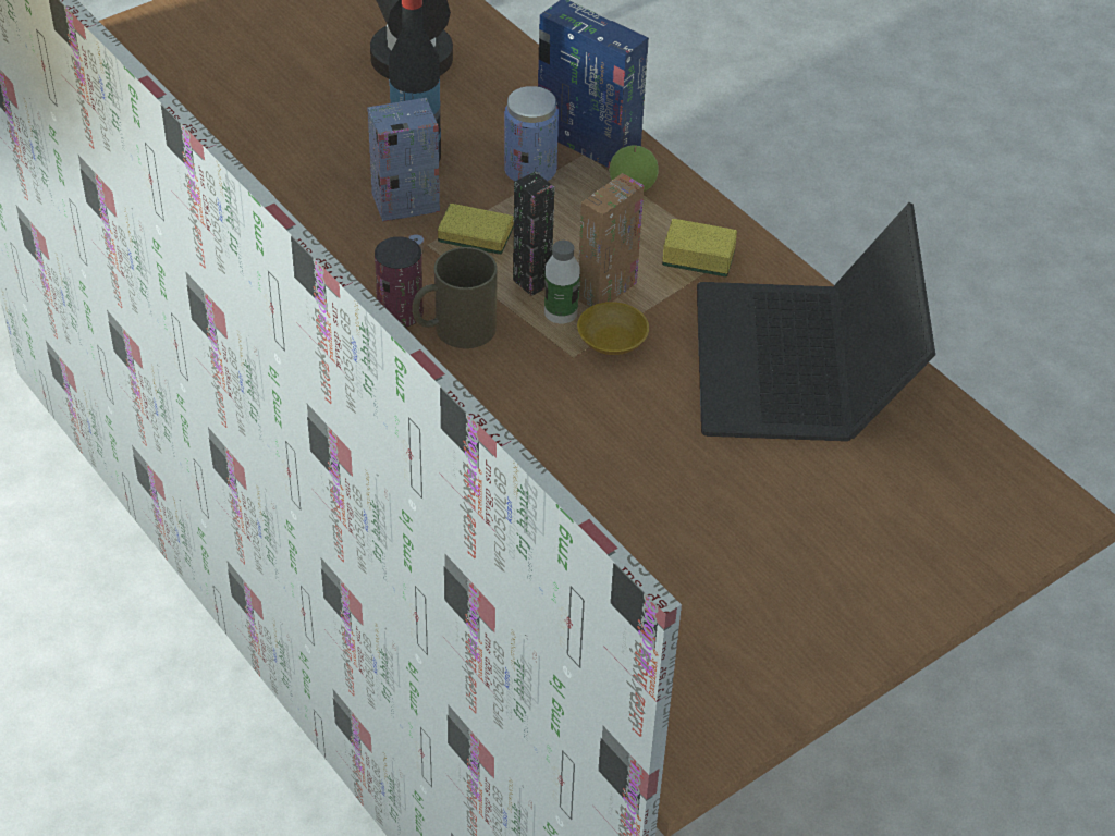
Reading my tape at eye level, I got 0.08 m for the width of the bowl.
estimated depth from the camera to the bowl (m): 2.3
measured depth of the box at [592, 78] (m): 2.43
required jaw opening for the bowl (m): 0.08
